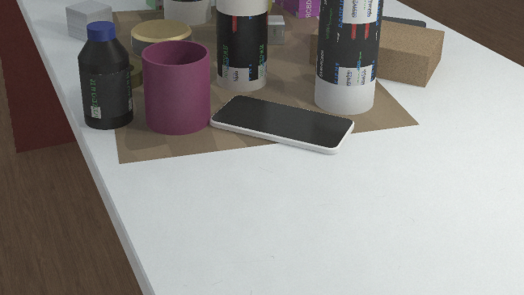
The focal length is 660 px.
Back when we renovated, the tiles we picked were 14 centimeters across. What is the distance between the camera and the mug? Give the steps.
Physical size ~ 7.2 cm
Edge pixels: (144, 89), (210, 86)
Size in pixels = sqrt((210 - 144)**2 + (89 - 86)**2) = 66 px
Distance = focal length * physical size / size in pixels = 660 * 7.2 / 66 = 72.0 cm
